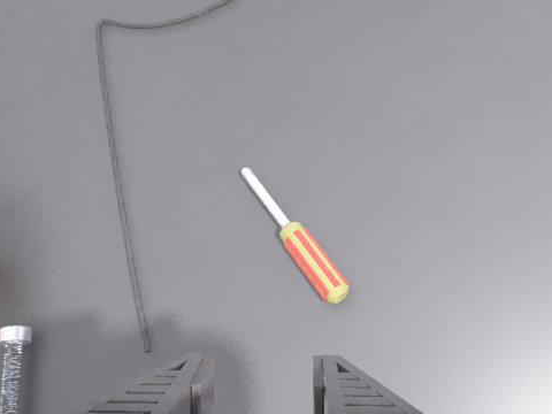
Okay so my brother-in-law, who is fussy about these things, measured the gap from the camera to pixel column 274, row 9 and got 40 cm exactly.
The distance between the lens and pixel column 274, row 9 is 40 cm.
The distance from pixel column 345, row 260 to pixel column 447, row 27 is 16.5 cm.
